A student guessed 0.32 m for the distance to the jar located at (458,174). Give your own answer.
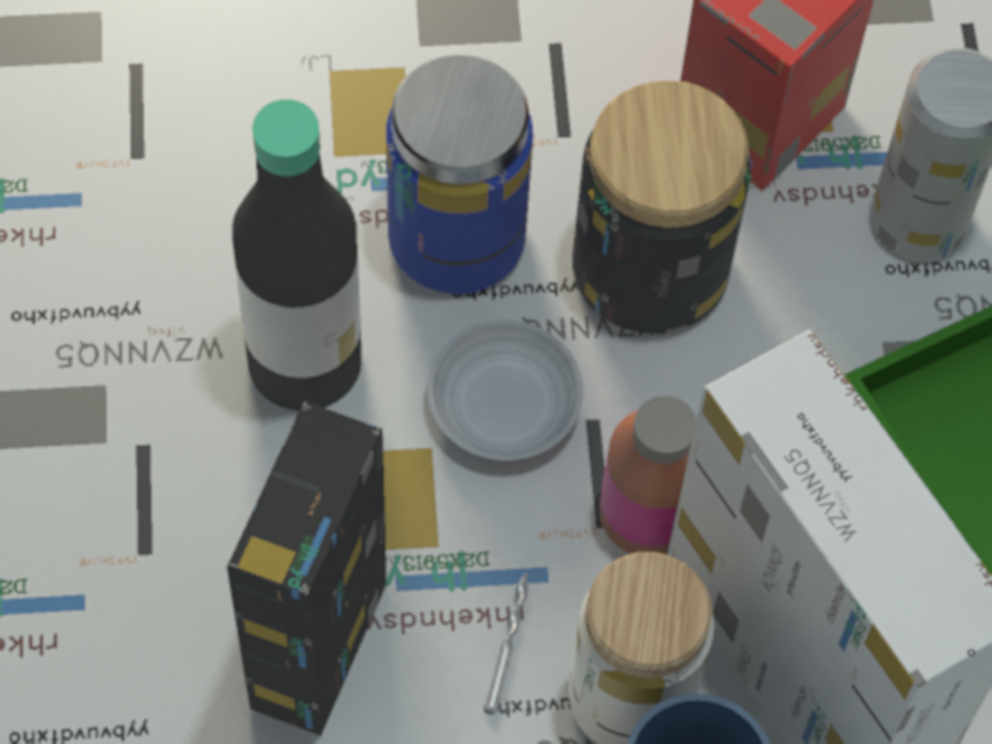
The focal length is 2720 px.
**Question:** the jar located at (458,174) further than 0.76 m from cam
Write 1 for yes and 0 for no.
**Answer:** 1

